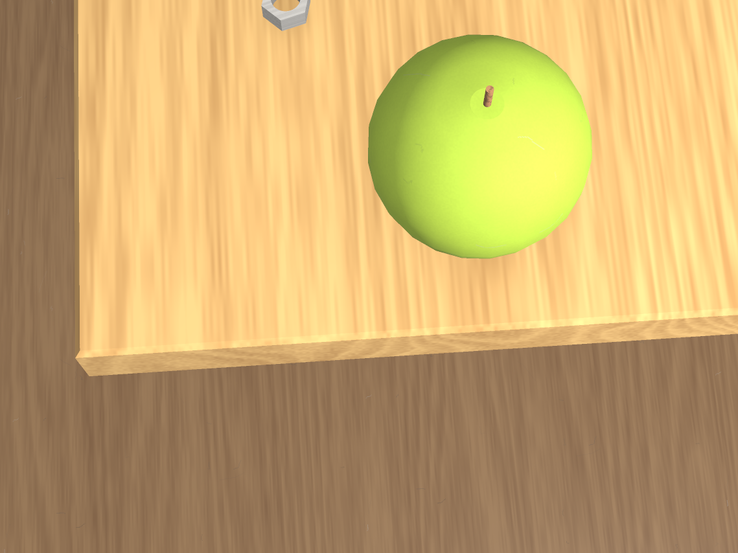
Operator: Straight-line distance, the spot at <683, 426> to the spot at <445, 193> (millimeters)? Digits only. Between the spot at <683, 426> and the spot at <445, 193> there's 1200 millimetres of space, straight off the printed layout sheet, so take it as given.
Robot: 1200
